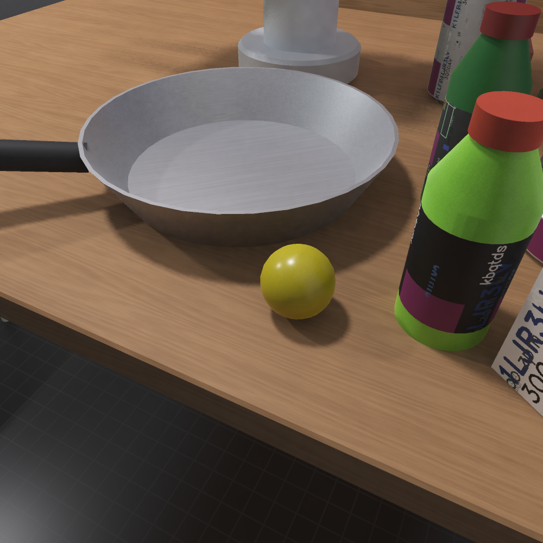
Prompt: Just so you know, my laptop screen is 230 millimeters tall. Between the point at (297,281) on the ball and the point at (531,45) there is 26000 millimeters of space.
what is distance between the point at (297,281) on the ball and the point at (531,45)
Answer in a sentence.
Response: It looks closer to 455 millimeters, so I'd double-check that 26000 millimeters.

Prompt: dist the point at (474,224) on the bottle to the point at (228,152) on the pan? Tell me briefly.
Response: ~258 millimeters

